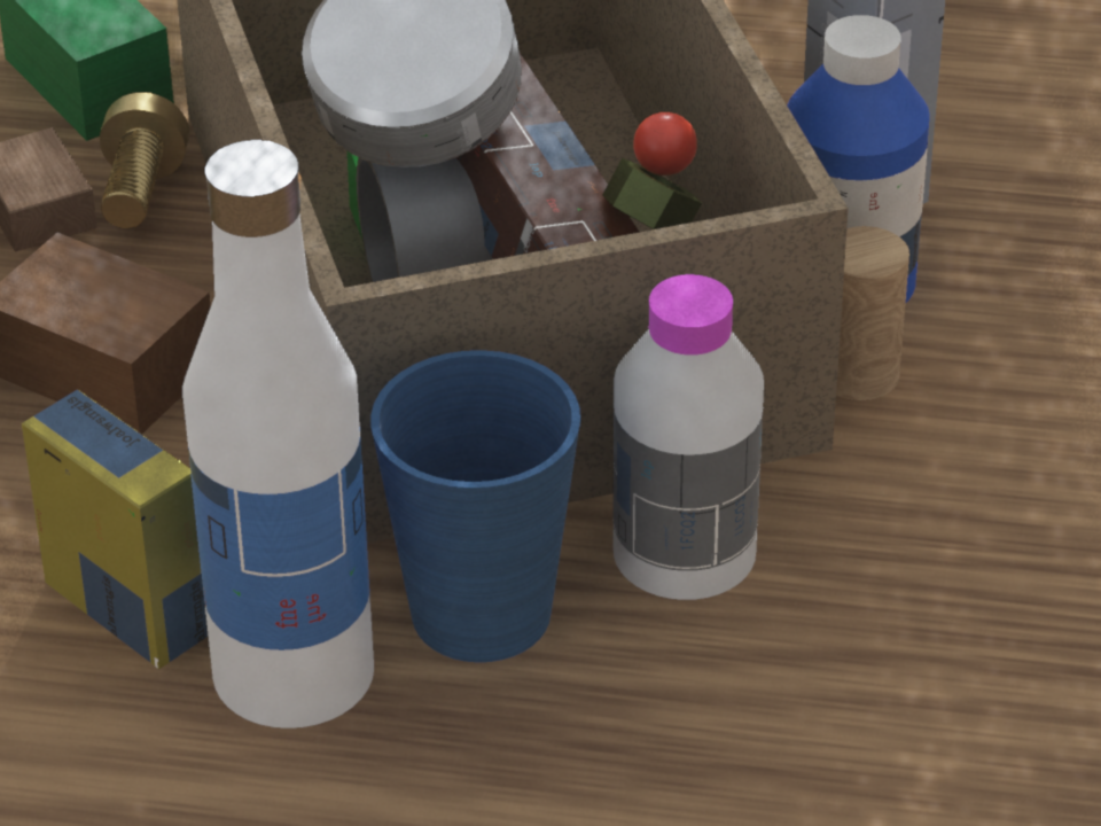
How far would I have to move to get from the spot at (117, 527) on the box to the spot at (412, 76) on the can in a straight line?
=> Roughly 22.9cm.
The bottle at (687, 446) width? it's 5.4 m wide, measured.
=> About 5.4cm, going by the photo. Is 5.4 m a typo?
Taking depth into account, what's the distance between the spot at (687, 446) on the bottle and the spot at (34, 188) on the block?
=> Roughly 36.2cm.
